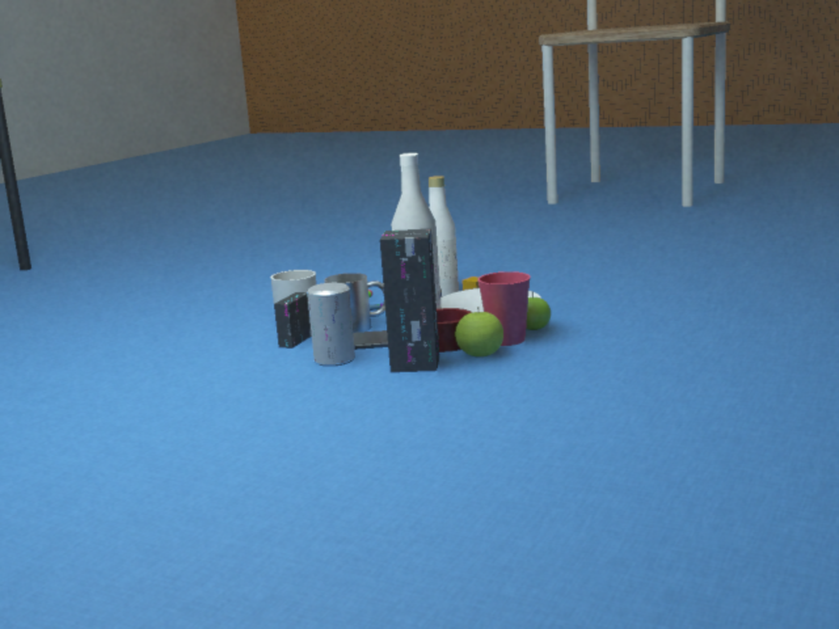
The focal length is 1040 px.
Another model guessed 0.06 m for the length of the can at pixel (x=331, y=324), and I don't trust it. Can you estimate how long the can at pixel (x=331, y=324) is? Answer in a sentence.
The longest visible dimension of the can at pixel (x=331, y=324) is 0.13 m.
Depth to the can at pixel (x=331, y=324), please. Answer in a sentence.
The can at pixel (x=331, y=324) is at a depth of 1.62 m.
